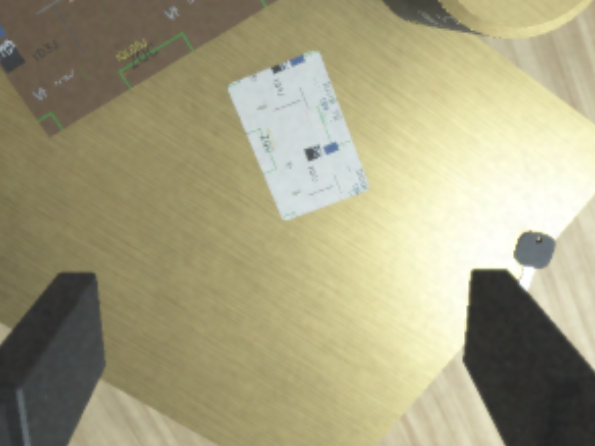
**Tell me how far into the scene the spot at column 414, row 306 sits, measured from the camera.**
Approx. 0.37m.

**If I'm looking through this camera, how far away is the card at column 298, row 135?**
Approx. 0.328m.

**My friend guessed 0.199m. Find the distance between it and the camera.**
Approx. 0.328m.

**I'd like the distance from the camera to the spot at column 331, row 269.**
Approx. 0.359m.

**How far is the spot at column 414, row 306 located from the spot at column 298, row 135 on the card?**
Approx. 0.129m.

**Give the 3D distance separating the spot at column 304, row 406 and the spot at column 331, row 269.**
Approx. 0.097m.

